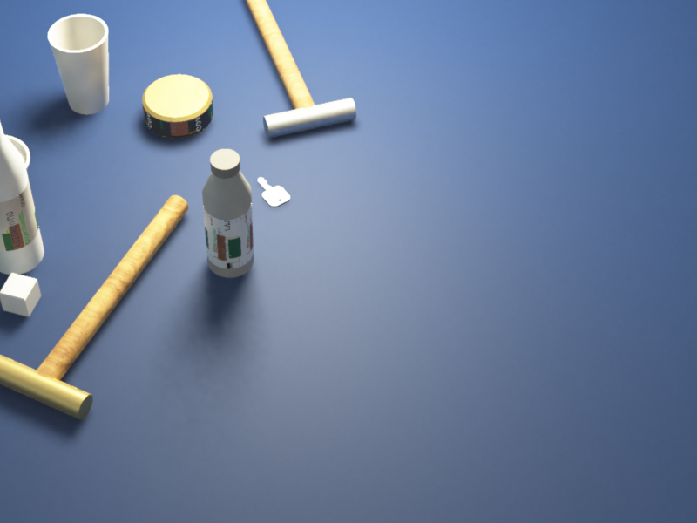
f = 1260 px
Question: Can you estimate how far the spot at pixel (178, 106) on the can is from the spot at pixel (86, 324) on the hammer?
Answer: 0.33 meters

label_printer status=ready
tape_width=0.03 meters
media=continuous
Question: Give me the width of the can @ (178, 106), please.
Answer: 0.08 meters

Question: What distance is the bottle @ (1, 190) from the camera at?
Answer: 1.29 meters

